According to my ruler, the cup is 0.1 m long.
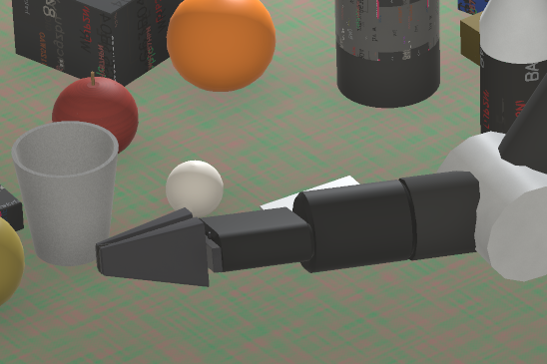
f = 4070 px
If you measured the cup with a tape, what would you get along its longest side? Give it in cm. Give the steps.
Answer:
Real size = 10.0 cm (from the question)
So the length is 10.0 cm.
